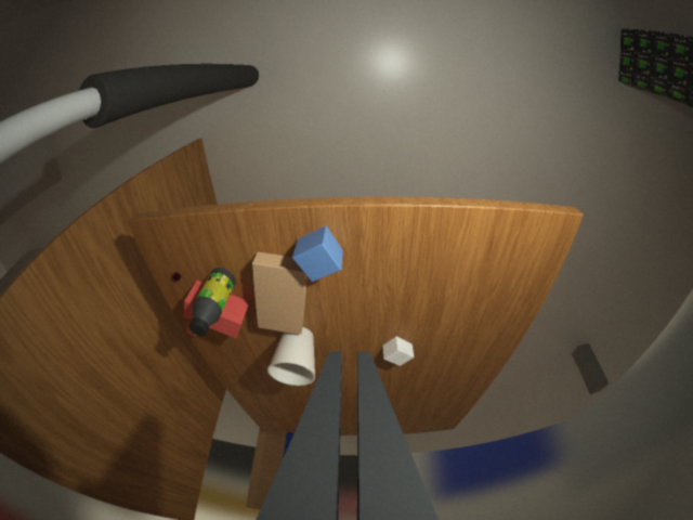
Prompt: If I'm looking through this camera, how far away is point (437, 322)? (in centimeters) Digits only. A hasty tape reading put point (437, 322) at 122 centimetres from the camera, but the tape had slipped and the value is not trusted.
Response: 52.6

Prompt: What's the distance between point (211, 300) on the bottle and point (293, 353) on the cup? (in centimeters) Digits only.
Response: 17.7

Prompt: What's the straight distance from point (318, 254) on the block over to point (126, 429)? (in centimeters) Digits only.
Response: 76.8

